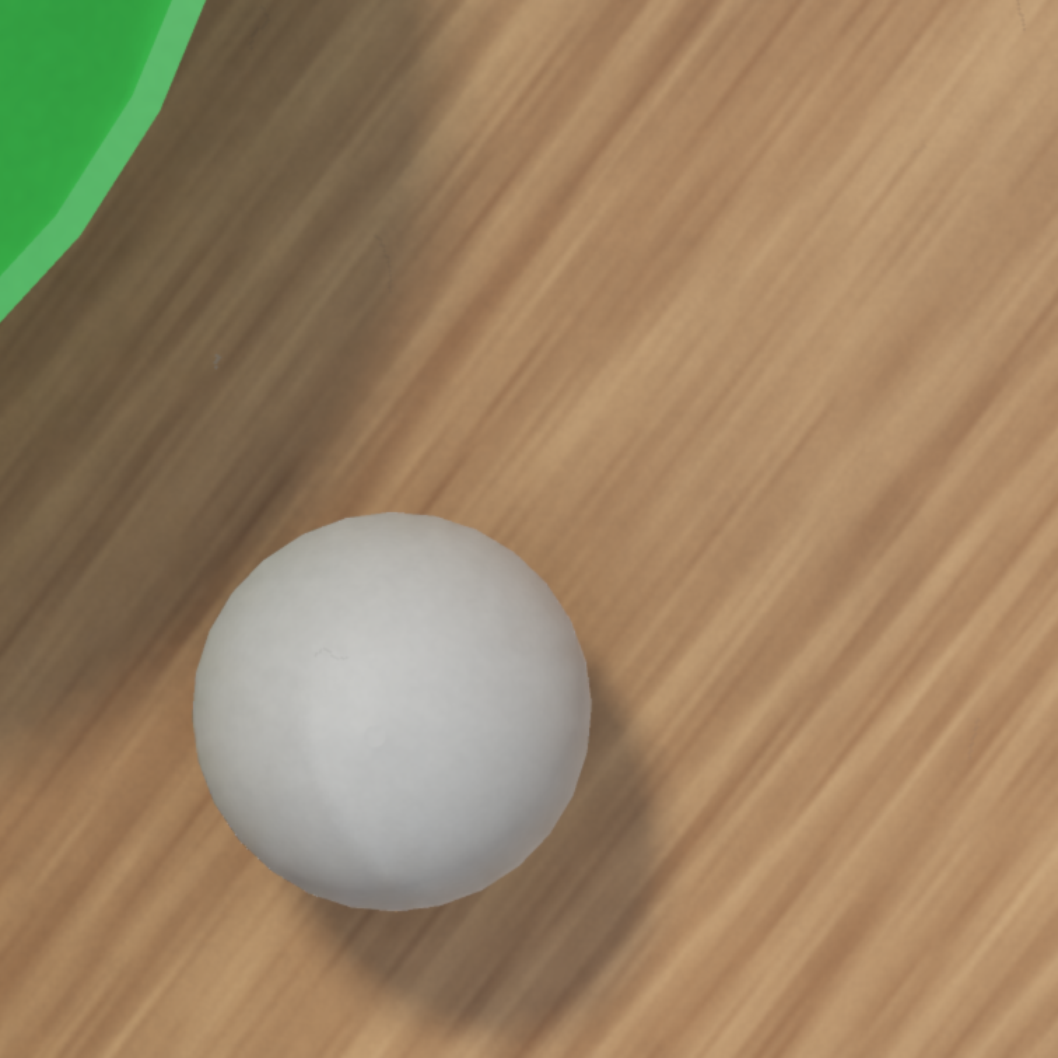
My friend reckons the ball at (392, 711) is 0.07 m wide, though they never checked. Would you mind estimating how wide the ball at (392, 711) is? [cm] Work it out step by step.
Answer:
Depth ≈ 32.1 cm
Edges: (251, 852), (532, 571)
Apparent size = √((532 - 251)² + (852 - 571)²) = 397 px
Focal length ≈ 3040 px
Physical size = depth × apparent size / focal length = 32.1 × 397 / 3040 = 4.2 cm
